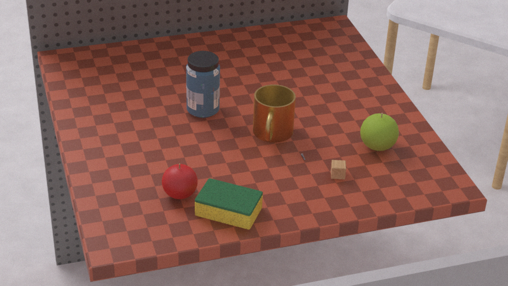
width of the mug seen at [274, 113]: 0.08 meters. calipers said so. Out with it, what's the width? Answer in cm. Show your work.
Real span = 8.0 cm (from the question)
Answer: 8.0 cm
